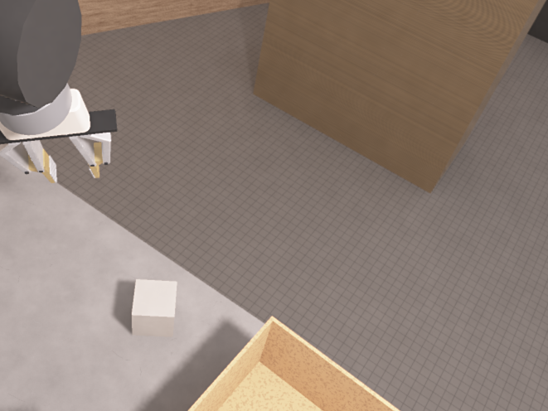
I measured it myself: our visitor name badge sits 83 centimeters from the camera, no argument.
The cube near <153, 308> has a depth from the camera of 80.7 centimeters.
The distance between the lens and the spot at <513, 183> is 254.9 centimeters.
